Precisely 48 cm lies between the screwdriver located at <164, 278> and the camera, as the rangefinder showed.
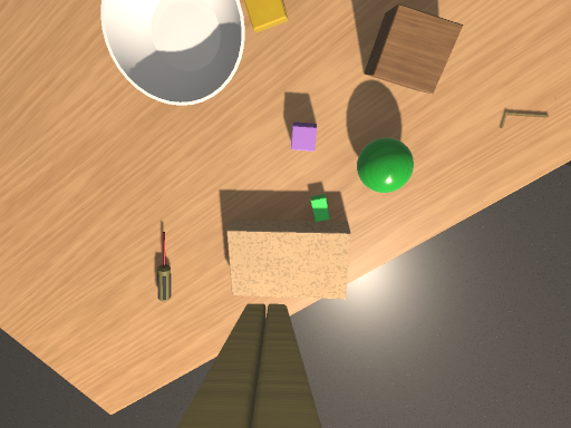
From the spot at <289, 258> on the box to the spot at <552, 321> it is 149.3 cm.
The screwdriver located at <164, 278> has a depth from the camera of 48 cm.
